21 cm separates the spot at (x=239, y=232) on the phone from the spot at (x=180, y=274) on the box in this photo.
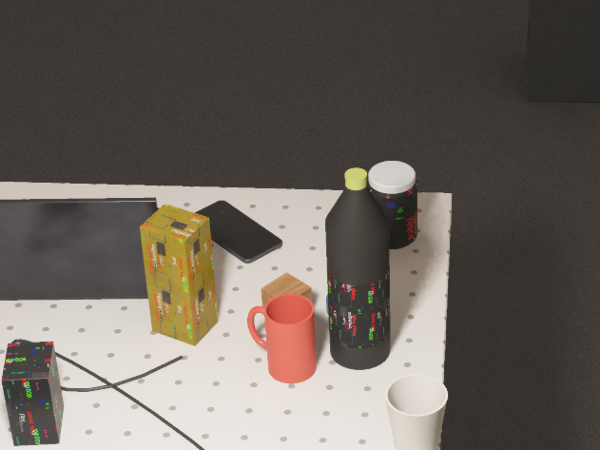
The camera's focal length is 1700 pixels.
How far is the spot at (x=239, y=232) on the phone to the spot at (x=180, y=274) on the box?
21 cm.
